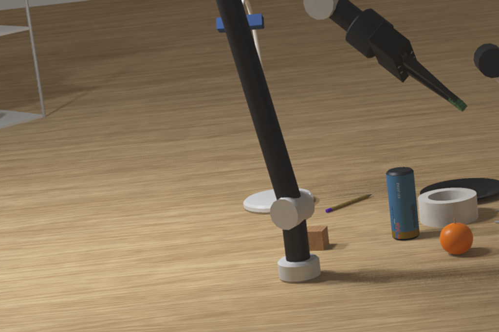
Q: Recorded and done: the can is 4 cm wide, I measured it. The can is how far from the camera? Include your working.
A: True size ≈ 4.0 cm, as given
Edge pixels: (389, 205), (416, 202)
Size in pixels = √((416 - 389)² + (205 - 202)²) = 27 px
Focal length ≈ 1600 px
Distance = focal length × true size / size in pixels = 1600 × 4.0 / 27 = 237.0 cm
